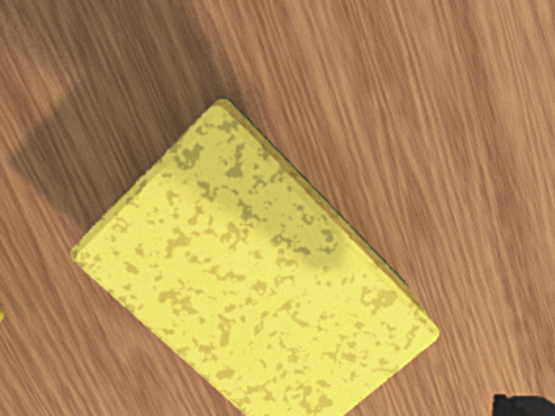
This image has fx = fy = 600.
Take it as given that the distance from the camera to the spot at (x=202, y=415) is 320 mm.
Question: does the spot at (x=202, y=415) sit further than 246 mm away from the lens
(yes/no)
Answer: yes

